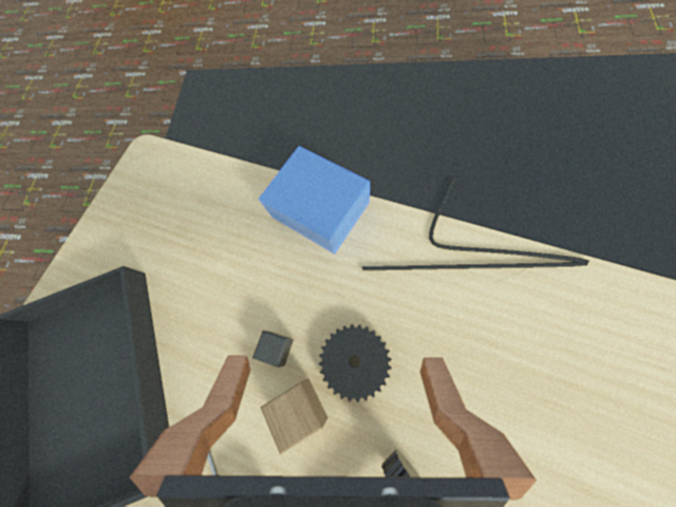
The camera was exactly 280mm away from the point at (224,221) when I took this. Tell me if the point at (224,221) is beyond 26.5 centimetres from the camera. Yes.
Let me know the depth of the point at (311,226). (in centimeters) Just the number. 22.7
